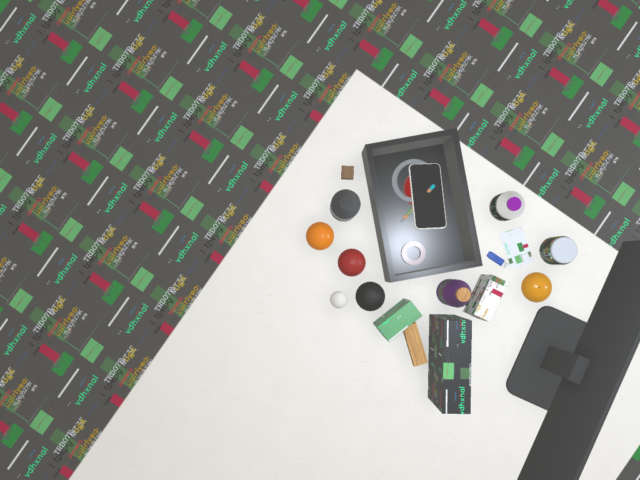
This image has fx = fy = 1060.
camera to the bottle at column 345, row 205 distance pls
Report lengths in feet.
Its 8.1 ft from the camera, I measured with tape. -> Seen from the camera, the bottle at column 345, row 205 lies at a depth of 8.1 ft.
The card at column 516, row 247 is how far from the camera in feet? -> The range from the camera to the card at column 516, row 247 is 8.8 ft.
